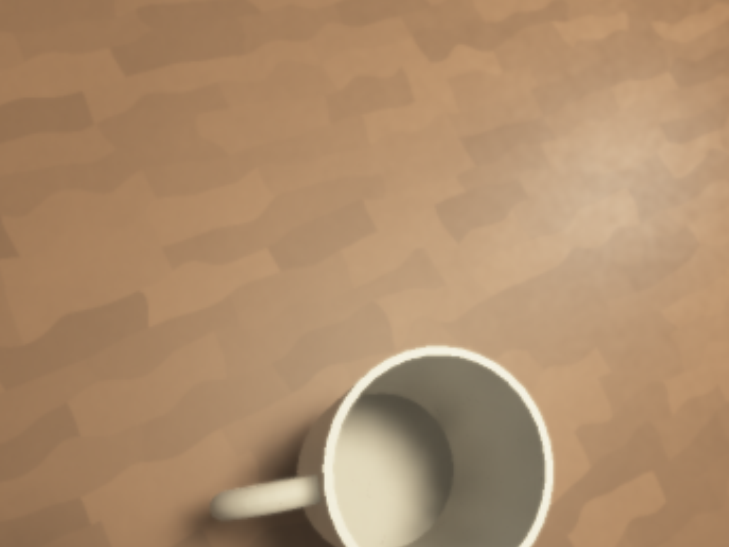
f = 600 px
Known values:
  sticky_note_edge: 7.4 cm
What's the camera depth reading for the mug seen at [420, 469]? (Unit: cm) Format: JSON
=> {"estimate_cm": 30.5}
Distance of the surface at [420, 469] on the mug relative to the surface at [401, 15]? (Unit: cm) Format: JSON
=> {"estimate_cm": 28.6}
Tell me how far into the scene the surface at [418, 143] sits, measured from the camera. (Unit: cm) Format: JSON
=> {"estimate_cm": 37.1}
